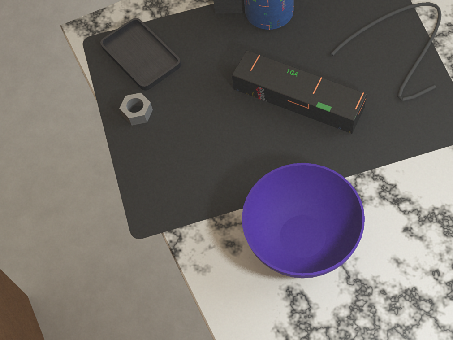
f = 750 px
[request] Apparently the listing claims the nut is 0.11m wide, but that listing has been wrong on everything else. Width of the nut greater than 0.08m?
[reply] no
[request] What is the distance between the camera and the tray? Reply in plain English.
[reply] 1.13m or so.
